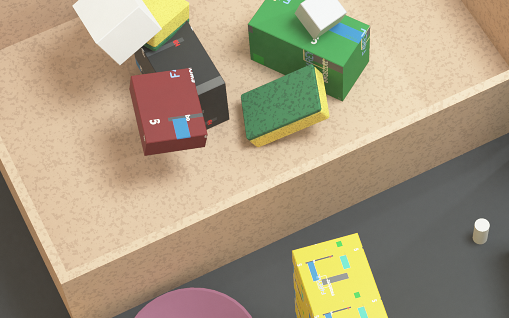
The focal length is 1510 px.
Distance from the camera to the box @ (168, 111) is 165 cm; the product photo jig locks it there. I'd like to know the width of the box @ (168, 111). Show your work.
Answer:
Distance = 165.0 cm, as given
Opposite edges: (136, 118), (200, 104)
Size in the image = sqrt((200 - 136)^2 + (118 - 104)^2) = 66 px
True size = distance * size in the image / focal length = 165.0 * 66 / 1510 = 7.2 cm
